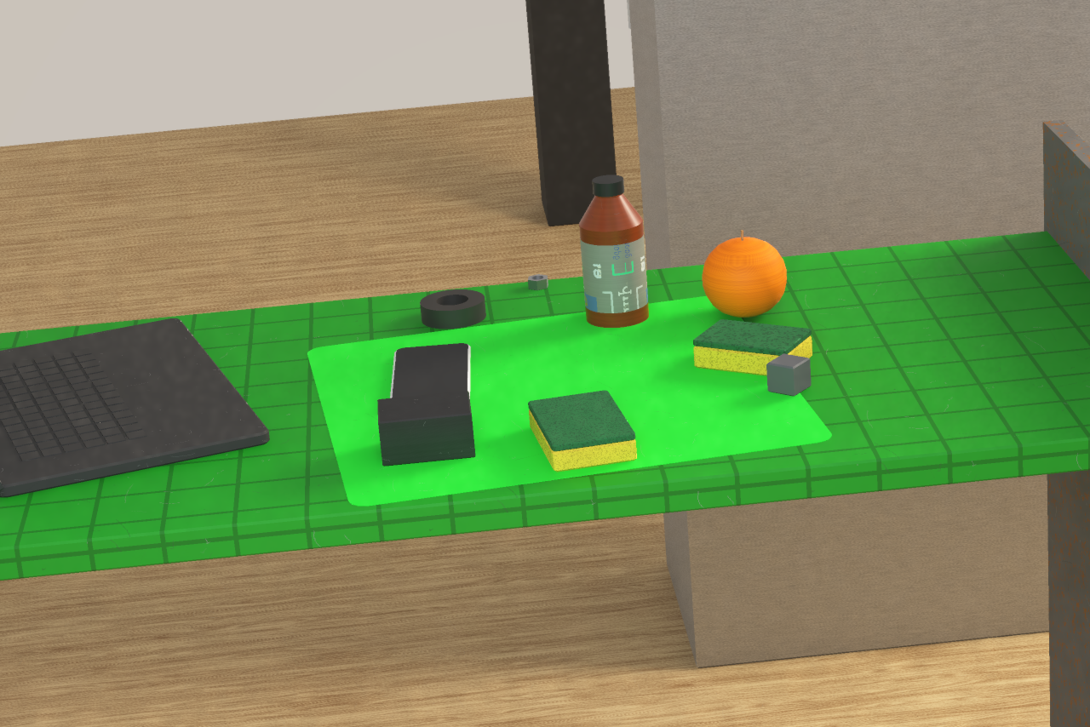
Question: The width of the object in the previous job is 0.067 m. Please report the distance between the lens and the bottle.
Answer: Around 2.52 m.

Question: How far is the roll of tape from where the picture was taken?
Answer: Around 2.57 m.

